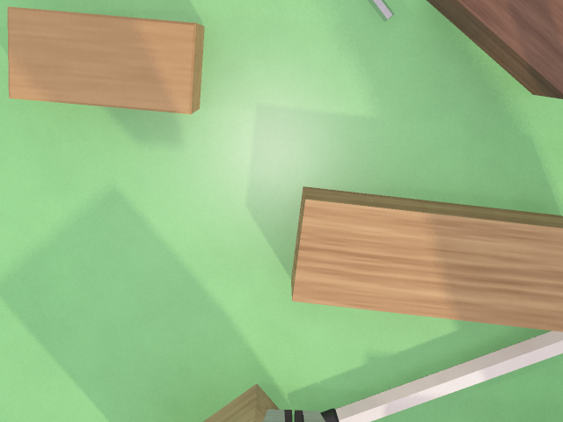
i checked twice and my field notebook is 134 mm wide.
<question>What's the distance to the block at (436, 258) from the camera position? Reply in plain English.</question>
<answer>The depth of the block at (436, 258) is 198 mm.</answer>
